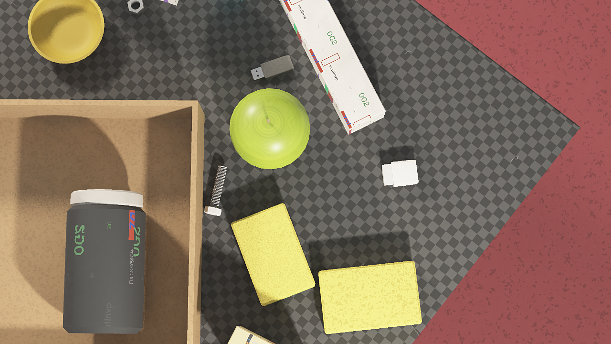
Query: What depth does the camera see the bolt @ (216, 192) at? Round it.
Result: 1.2 metres
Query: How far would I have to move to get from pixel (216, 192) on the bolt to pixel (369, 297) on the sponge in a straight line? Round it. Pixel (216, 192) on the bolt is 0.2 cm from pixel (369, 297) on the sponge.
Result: It looks closer to 0.2 metres, so I'd double-check that 0.2 cm.
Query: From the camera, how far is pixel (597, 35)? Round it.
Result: 2 metres
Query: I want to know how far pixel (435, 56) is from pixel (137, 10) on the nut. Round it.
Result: 0.3 metres
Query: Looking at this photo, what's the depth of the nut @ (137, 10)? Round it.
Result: 1.3 metres
